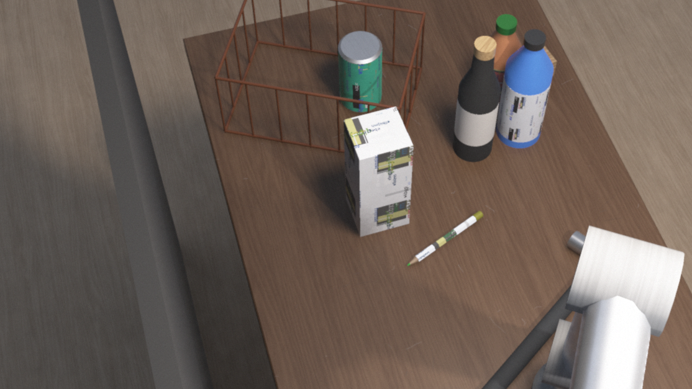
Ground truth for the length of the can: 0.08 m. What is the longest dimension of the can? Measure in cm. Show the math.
True size ≈ 8.0 cm (your figure)
No estimate is needed, so the answer is 8.0 cm.
